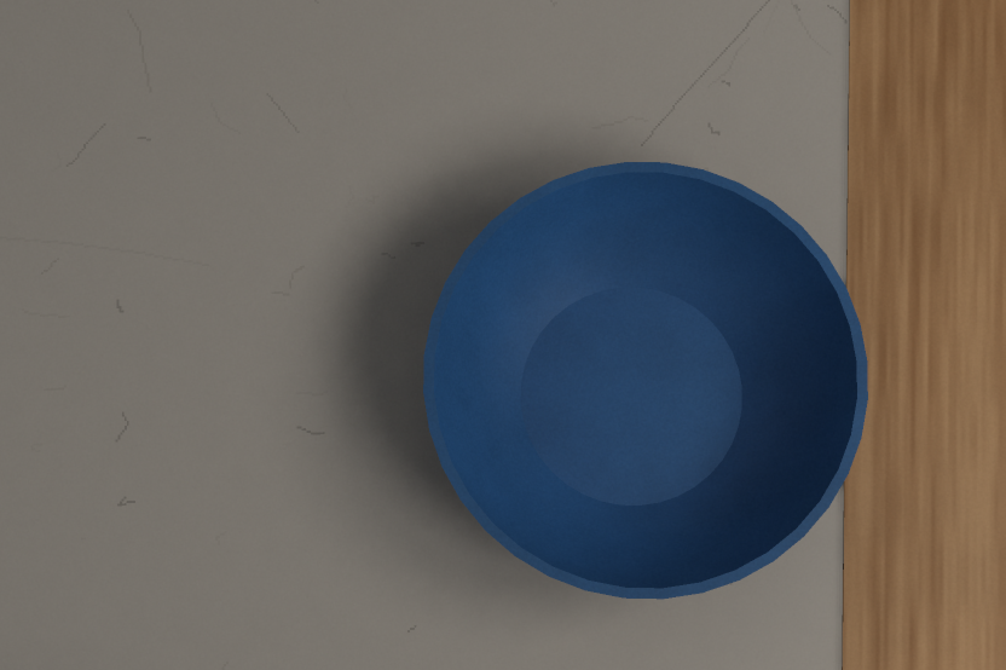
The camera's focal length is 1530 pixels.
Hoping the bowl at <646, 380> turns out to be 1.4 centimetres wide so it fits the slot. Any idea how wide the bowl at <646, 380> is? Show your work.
Depth: about 43.0 cm
Edge pixels: (423, 380), (867, 380)
Size in pixels = 867 - 423 = 444 px
Real size = depth * size in pixels / focal length = 43.0 * 444 / 1530 = 12.5 cm
